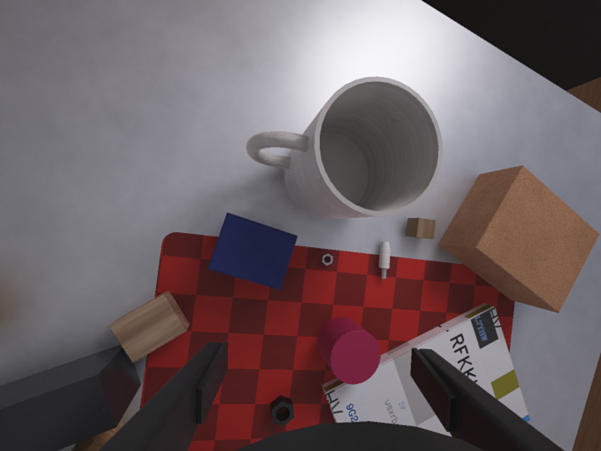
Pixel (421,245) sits 30.2 centimetres from the camera.
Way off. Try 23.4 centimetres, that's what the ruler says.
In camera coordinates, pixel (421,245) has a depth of 23.4 centimetres.
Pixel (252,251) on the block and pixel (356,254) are 8.6 centimetres apart.
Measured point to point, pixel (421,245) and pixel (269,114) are 15.2 centimetres apart.
